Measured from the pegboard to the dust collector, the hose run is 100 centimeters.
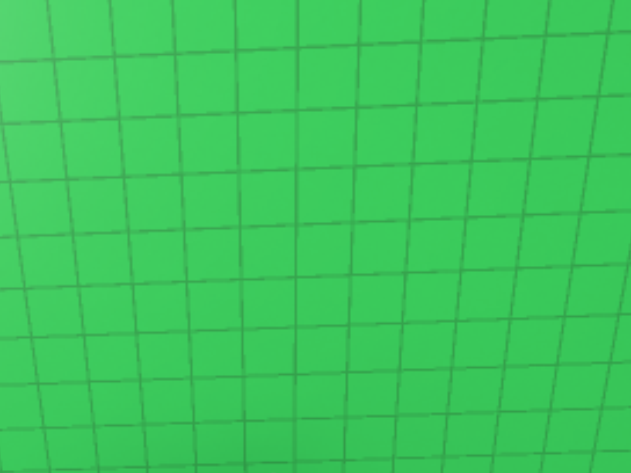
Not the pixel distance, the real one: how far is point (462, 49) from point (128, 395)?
7.2 centimeters.
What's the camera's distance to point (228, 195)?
12.4 centimeters.
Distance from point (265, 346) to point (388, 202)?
2.9 centimeters.
